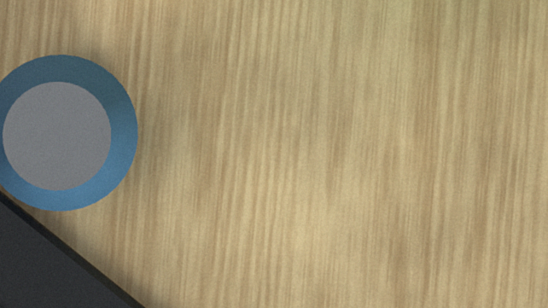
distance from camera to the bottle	54.6 cm
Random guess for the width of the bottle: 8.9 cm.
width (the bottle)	4.5 cm
